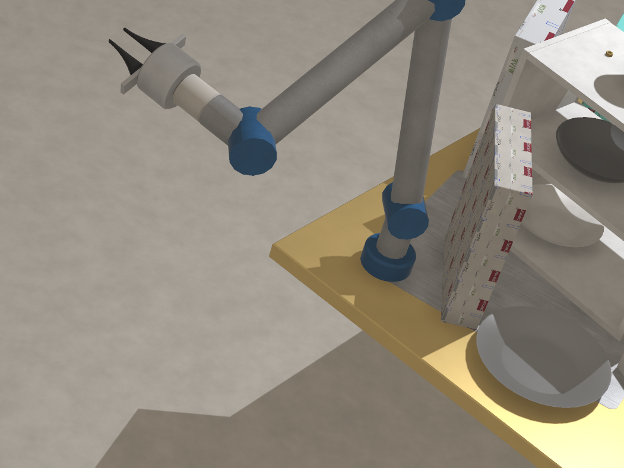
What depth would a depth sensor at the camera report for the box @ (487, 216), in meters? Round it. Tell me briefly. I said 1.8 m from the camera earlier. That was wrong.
2.3 m.

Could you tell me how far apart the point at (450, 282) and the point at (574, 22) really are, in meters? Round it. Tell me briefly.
About 2.6 m apart.

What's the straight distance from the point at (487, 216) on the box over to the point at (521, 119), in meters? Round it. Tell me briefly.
~0.2 m

